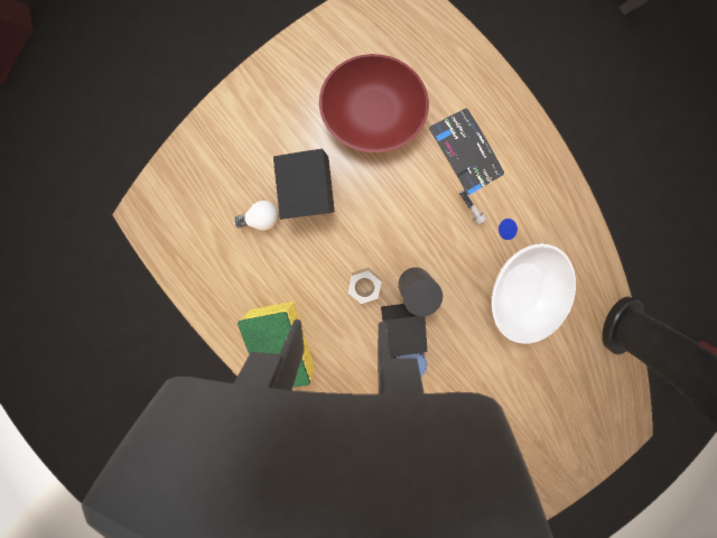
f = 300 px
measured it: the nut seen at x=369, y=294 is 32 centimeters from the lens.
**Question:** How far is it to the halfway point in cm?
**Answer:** 16 centimeters

